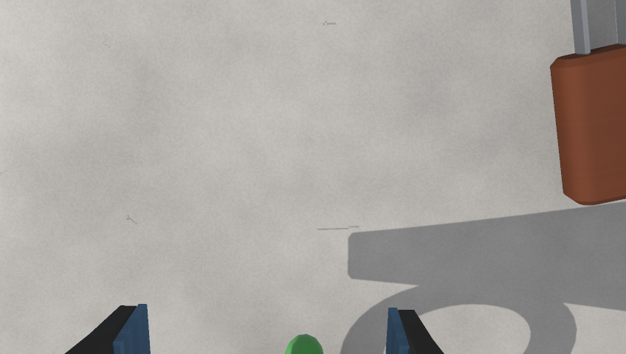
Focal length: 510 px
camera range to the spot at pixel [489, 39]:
15.8 cm
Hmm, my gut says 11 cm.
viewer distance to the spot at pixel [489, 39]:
15.8 cm
